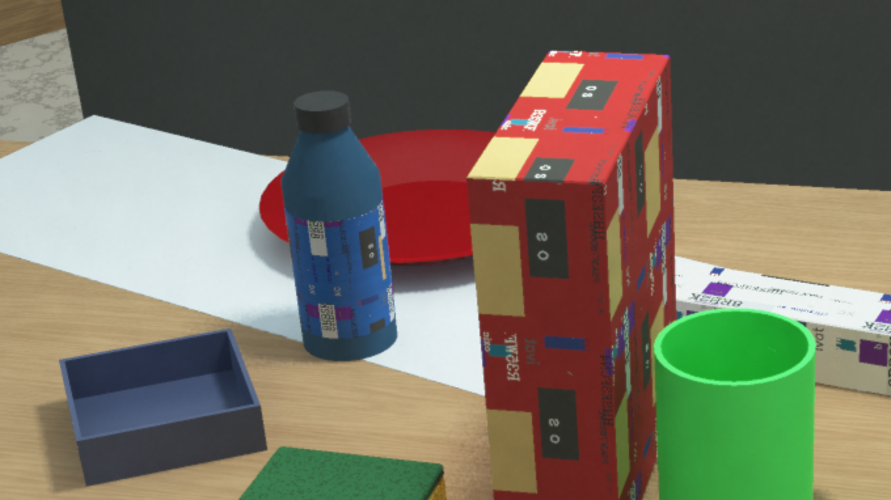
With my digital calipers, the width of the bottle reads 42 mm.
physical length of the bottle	120 mm
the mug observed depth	705 mm
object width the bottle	42 mm
